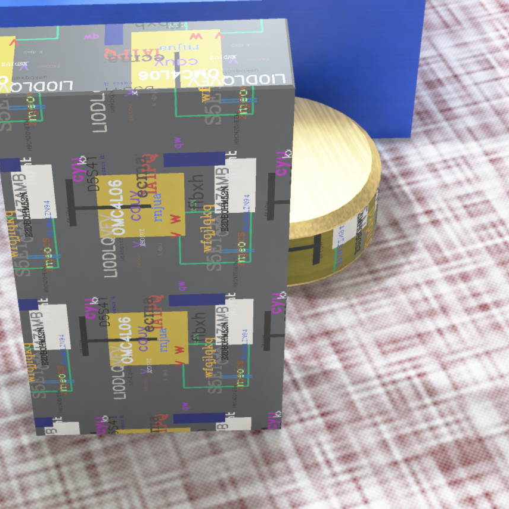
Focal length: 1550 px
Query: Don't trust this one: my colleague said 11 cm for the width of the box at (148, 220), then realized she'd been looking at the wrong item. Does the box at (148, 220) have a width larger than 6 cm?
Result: yes
